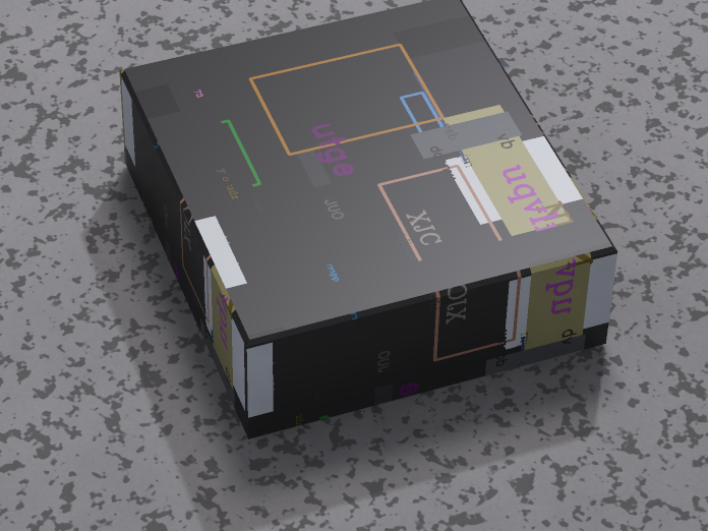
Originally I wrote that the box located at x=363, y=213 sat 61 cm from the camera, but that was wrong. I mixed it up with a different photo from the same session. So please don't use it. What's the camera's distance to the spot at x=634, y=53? Roughly 55.4 cm.
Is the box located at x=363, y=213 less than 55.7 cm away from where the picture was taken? yes
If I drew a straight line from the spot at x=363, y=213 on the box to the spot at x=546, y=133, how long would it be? Estimated: 7 cm.
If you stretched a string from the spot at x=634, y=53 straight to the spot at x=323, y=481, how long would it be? Just about 13.8 cm.
